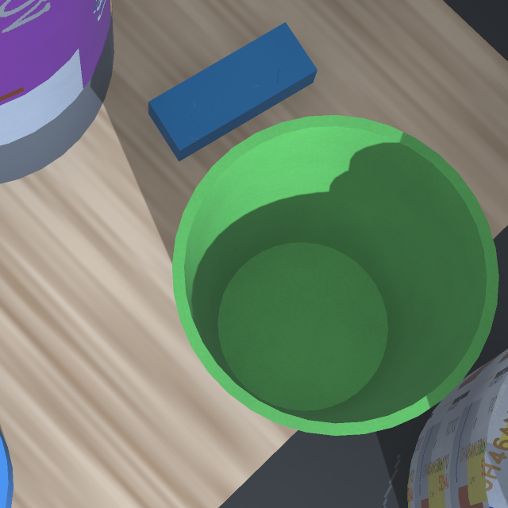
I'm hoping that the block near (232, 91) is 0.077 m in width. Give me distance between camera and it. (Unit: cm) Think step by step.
True size ≈ 2.0 cm
Edges: (216, 62), (249, 119)
Size in the image = √((249 - 216)² + (119 - 62)²) = 66 px
Focal length ≈ 1580 px
Distance from the camera = focal length · true size / size in the image = 1580 · 2.0 / 66 = 47.9 cm
